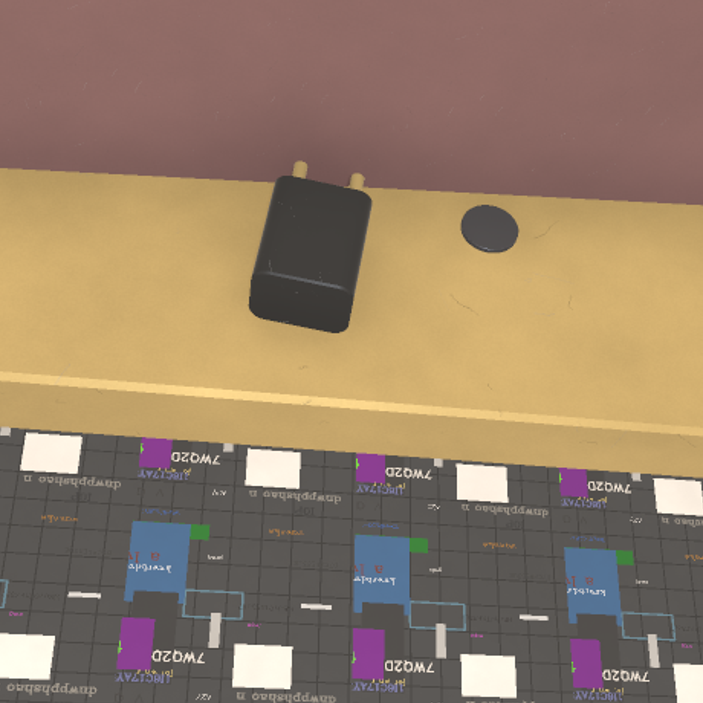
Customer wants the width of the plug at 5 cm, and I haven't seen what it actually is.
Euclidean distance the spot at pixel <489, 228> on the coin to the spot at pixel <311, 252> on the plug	7.5 cm.
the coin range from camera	50.2 cm.
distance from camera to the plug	45.2 cm.
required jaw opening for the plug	3.1 cm.
